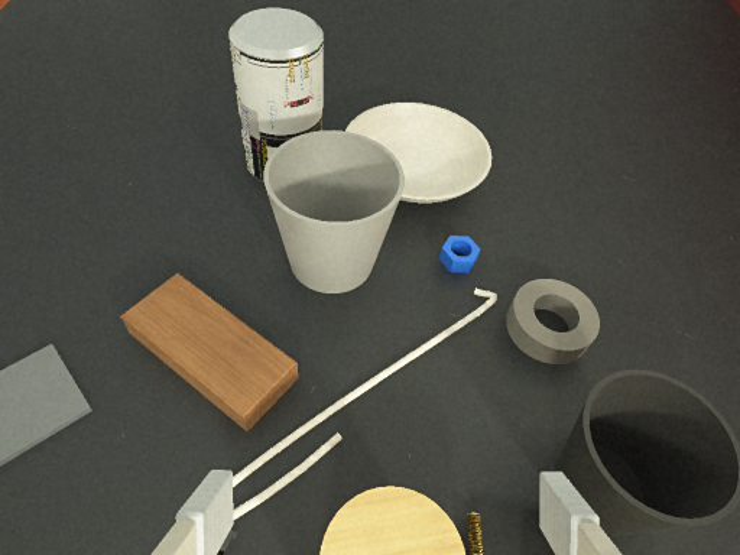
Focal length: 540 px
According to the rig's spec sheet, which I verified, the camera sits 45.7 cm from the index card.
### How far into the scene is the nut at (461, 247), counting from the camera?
Depth: 42.1 cm.

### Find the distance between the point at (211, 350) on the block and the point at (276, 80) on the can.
It comes to 18.9 cm.

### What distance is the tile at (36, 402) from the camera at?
Roughly 32 cm.

